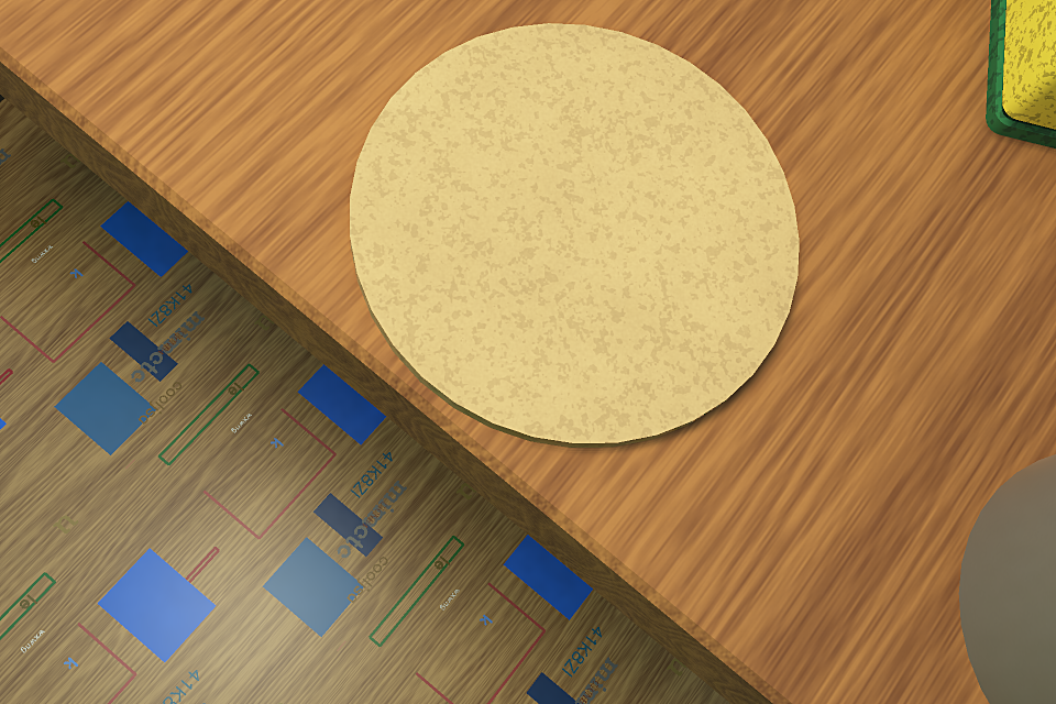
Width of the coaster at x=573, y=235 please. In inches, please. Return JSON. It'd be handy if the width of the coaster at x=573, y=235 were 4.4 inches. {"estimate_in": 3.8}
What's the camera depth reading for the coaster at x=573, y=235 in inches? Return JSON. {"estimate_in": 8.8}
